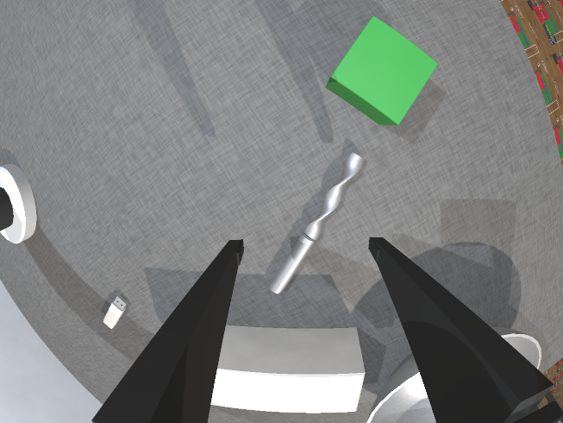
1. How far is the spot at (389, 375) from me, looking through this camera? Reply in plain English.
The camera is separated from the spot at (389, 375) by 24.4 centimetres.
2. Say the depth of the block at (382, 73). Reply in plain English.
Along the camera's viewing axis, the block at (382, 73) is 12.8 centimetres out.
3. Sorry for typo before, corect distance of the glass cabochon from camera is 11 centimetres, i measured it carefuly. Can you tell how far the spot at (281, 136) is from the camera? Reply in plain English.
Relative to the camera, the spot at (281, 136) sits at a depth of 18.5 centimetres.
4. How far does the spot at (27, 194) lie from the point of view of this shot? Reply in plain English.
The distance from the camera to the spot at (27, 194) is 21.3 centimetres.
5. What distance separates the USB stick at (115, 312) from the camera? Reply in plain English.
The USB stick at (115, 312) is at a depth of 24 centimetres.
